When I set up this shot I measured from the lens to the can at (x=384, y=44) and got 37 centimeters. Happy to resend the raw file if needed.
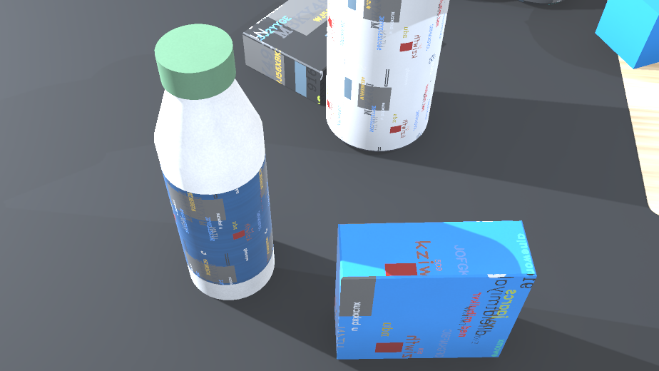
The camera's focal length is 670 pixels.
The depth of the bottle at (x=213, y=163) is 29 centimeters.
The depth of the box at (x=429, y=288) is 30 centimeters.
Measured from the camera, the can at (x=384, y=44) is 37 centimeters away.
